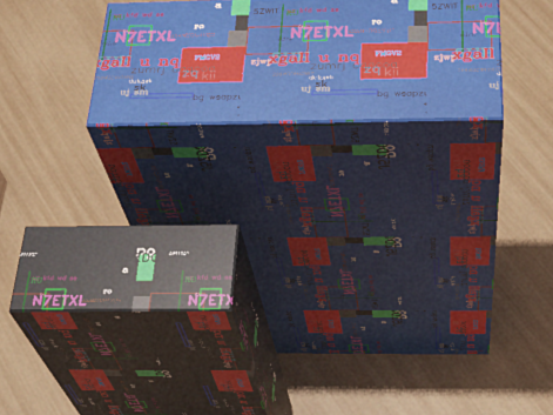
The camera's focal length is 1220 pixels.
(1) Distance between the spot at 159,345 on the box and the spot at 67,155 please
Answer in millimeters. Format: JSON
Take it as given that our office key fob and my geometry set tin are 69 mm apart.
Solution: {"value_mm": 265}
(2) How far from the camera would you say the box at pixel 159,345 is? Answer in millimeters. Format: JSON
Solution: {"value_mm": 465}
